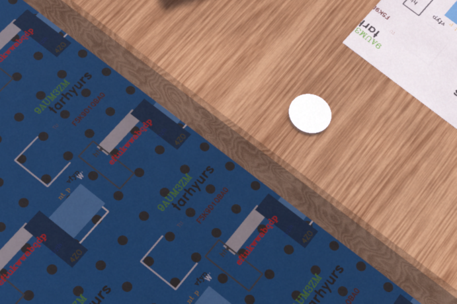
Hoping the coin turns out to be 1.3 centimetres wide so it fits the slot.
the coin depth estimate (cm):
43.5
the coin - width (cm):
1.8
